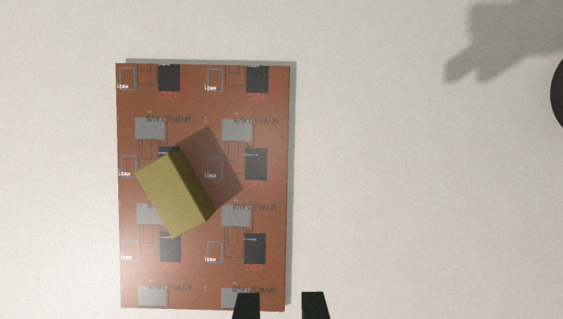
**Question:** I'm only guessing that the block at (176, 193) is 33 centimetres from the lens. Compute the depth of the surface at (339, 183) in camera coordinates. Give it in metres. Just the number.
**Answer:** 0.293

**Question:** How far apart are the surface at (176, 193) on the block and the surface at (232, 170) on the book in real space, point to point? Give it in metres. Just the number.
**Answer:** 0.053

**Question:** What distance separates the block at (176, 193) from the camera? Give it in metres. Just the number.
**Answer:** 0.248

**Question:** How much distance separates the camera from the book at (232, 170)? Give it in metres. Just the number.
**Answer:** 0.283

